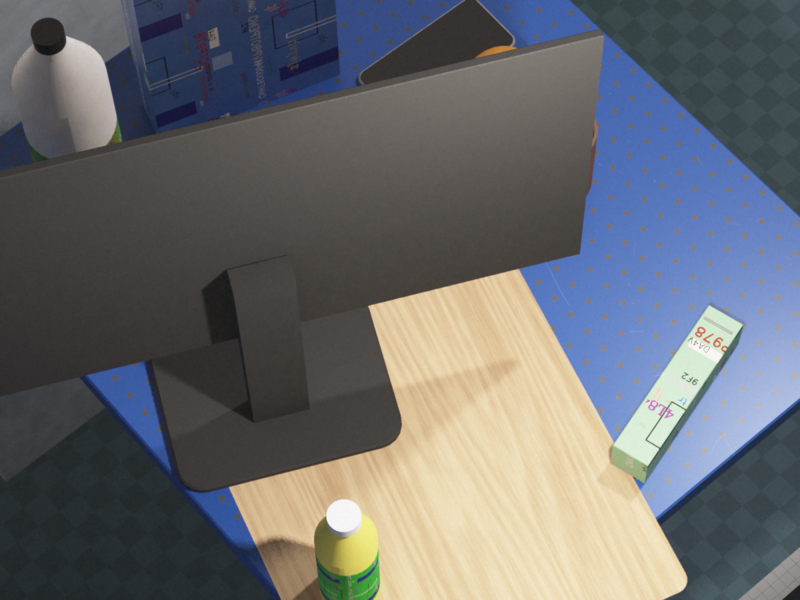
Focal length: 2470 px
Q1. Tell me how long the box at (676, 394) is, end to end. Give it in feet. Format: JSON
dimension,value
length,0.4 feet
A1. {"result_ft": 0.4}

